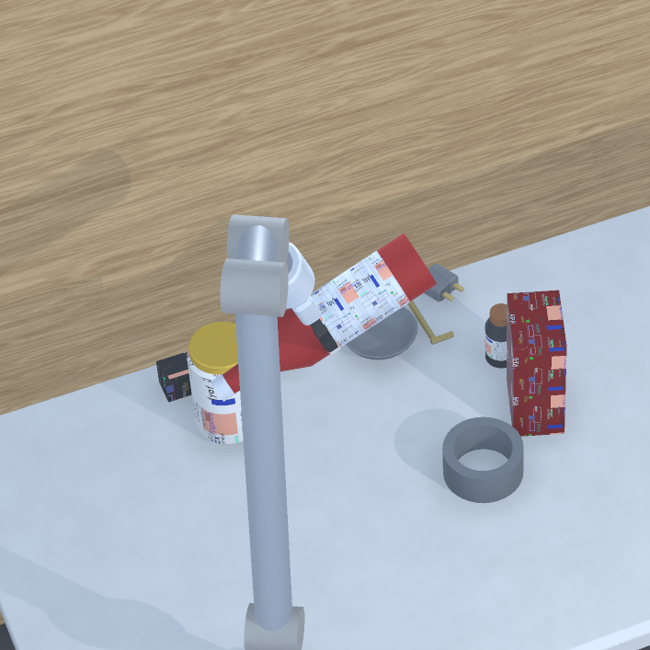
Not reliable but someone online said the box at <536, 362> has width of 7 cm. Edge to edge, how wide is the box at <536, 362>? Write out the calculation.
Depth ≈ 332.1 cm
Opposite edges: (507, 363), (565, 363)
Apparent size = 565 - 507 = 58 px
Focal length ≈ 2620 px
Actual size = depth * apparent size / focal length = 332.1 * 58 / 2620 = 7.4 cm
